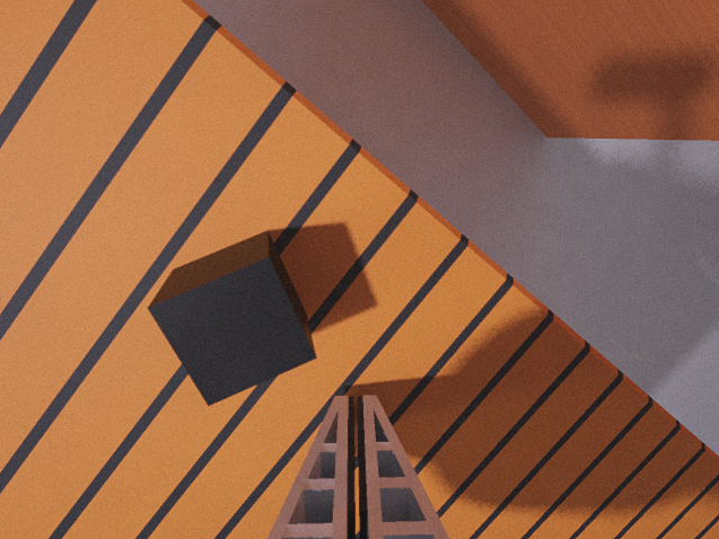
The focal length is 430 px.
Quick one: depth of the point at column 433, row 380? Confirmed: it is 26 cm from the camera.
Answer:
26 cm
